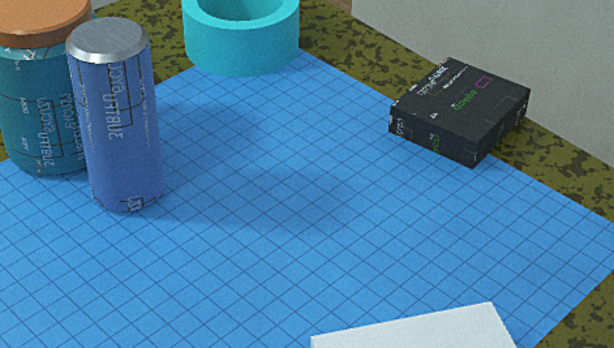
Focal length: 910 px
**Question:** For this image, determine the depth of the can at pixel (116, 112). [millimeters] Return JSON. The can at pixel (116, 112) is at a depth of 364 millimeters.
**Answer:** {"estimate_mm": 364}

